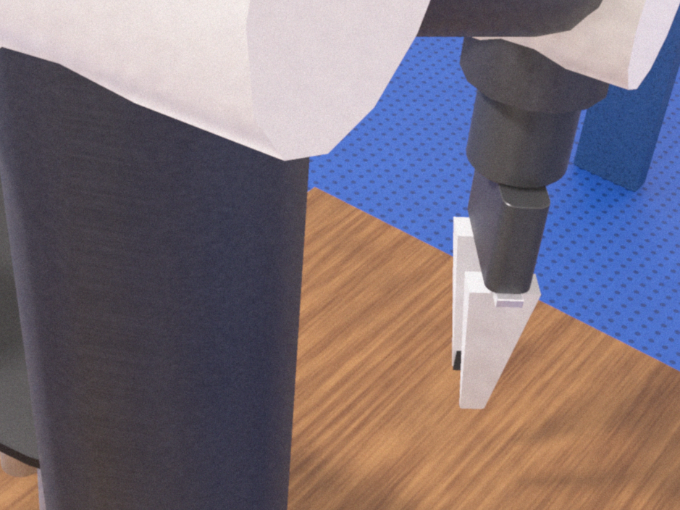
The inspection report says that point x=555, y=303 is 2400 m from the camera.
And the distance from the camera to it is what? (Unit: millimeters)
Roughly 2378mm. The 2400 m figure must have the wrong number or unit.
